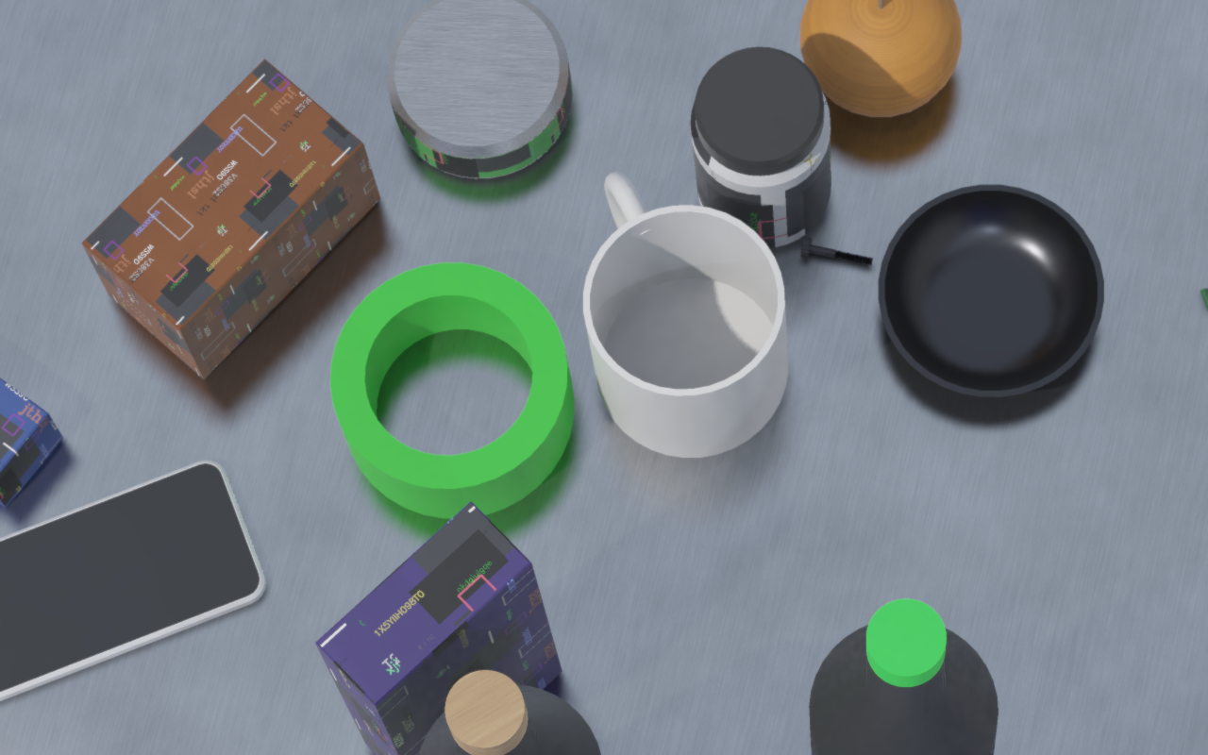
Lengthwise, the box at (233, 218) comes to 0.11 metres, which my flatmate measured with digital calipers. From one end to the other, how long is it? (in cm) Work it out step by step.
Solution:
Actual size ~ 11.0 cm (given)
Answer: 11.0 cm
